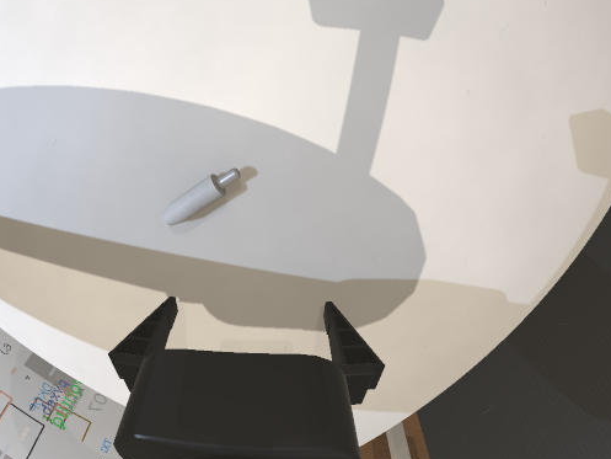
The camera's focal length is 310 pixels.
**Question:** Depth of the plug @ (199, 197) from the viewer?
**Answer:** Roughly 13.4 centimeters.

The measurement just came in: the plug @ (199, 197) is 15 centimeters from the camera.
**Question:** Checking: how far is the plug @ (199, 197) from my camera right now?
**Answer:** 15 centimeters.

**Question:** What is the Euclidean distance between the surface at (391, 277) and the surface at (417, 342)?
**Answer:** Roughly 7.1 centimeters.

